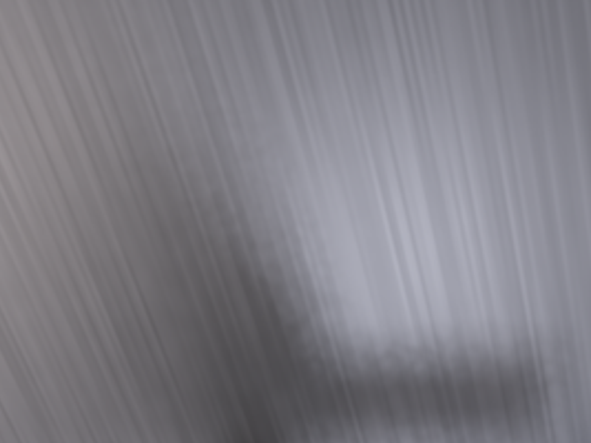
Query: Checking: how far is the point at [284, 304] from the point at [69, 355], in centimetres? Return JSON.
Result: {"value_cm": 3.2}
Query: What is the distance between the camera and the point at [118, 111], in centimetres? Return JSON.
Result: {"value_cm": 9.9}
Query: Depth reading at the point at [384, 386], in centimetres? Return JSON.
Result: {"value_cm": 11.3}
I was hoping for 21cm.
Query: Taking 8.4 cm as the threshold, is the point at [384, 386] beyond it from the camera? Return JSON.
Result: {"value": true}
